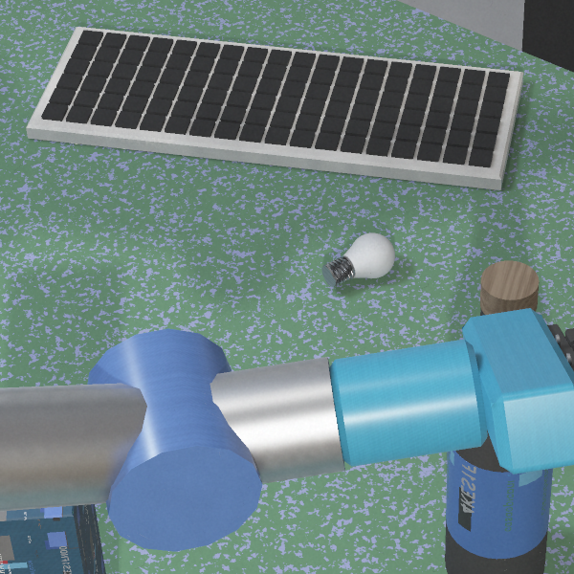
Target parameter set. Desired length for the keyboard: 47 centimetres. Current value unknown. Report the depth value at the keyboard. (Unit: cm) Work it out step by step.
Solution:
Actual span ≈ 35.7 cm
Edge pixels: (49, 80), (511, 131)
Span in pixels = √((511 − 49)² + (131 − 80)²) = 465 px
Focal length ≈ 1940 px
Depth = focal length × actual span / span in pixels = 1940 × 35.7 / 465 = 148.9 cm
